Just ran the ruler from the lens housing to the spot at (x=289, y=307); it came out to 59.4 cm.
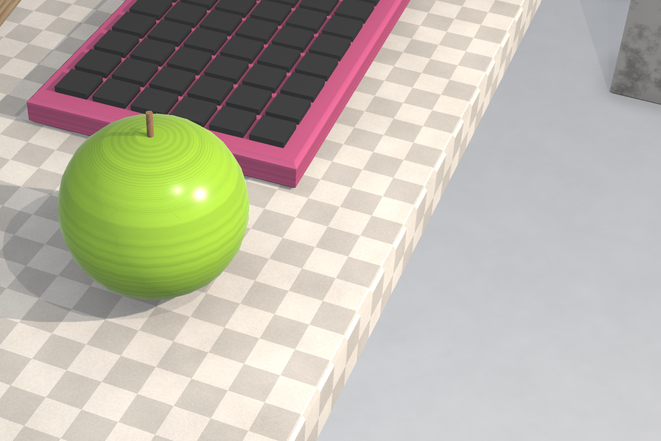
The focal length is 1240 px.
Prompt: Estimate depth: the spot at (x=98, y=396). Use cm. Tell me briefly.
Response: It's 54.5 cm away.

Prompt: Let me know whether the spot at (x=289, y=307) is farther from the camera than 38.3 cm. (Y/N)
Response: Y

